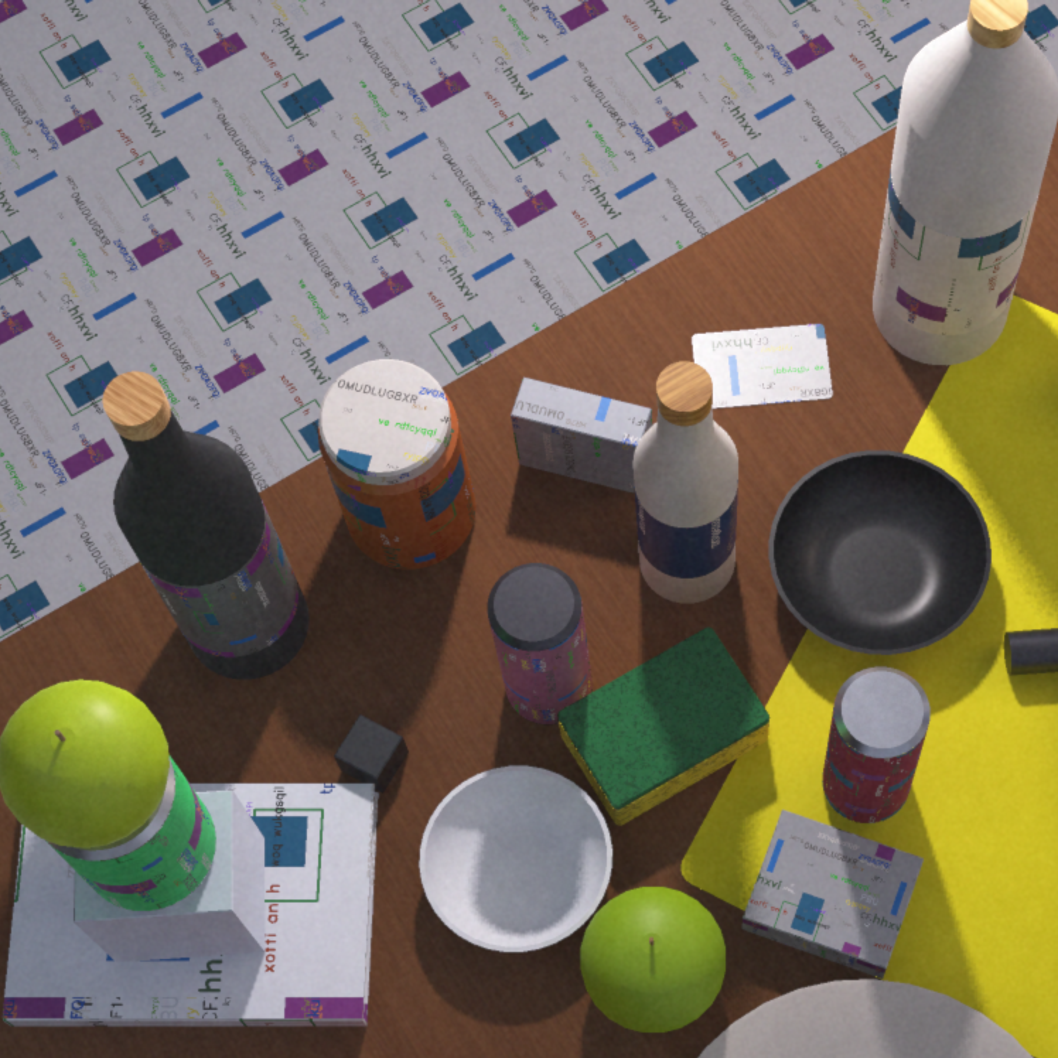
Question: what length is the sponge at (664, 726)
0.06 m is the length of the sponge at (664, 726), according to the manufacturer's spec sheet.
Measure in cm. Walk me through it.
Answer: Actual size = 6.0 cm, as given
Answer: 6.0 cm
